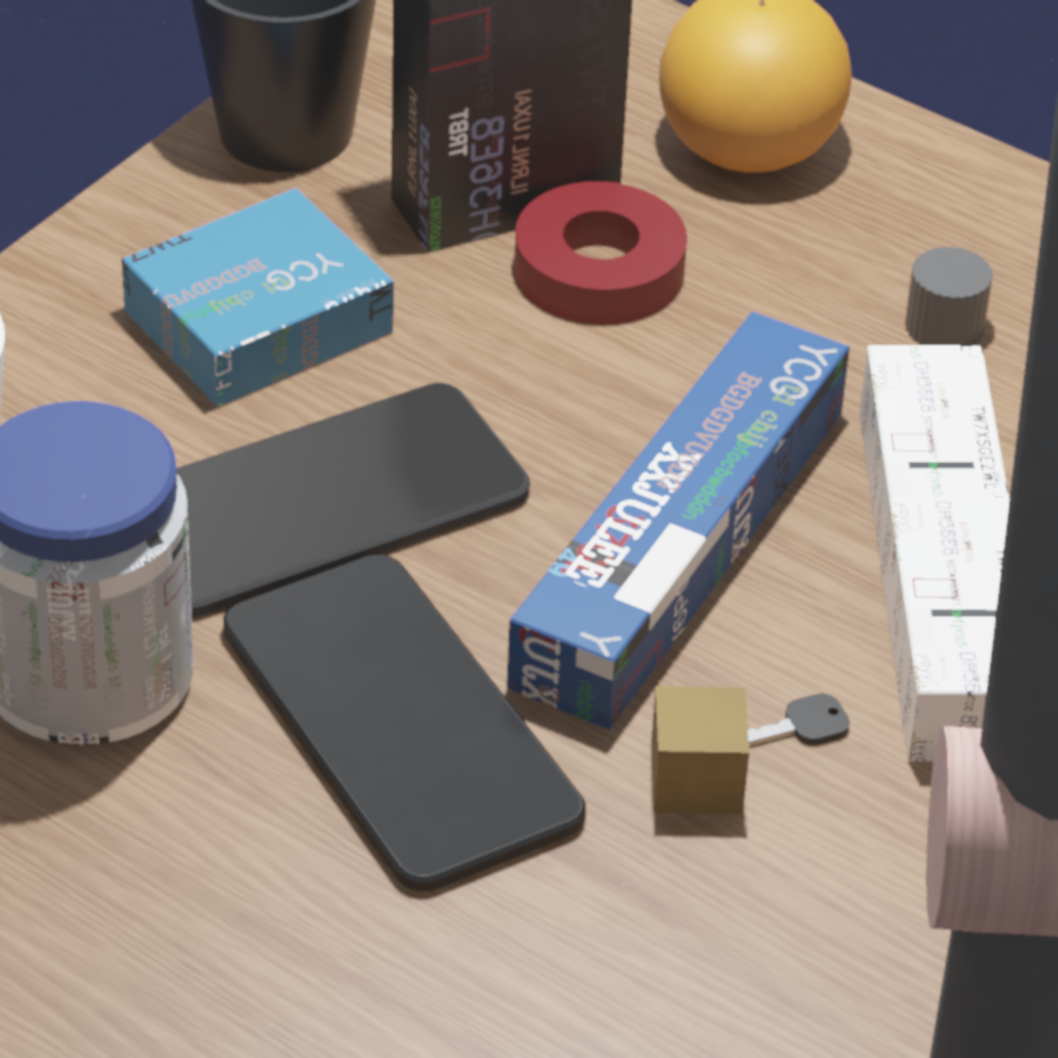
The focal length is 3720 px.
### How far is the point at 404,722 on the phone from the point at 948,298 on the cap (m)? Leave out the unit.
0.3

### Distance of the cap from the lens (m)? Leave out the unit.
1.5

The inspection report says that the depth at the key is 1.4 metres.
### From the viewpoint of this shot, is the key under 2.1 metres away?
yes

